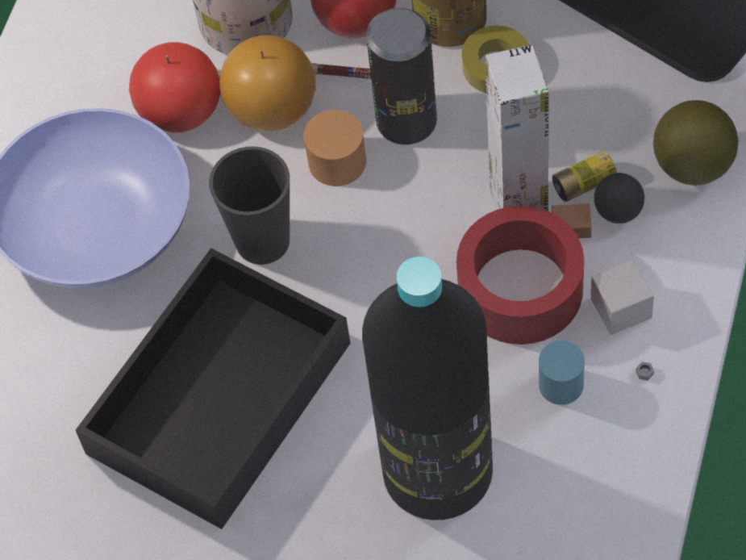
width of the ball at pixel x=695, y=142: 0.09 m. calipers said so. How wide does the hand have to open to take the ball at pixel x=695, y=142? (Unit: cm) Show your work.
True size = 9.0 cm, as given
There's nothing to calculate: the width is 9.0 cm.
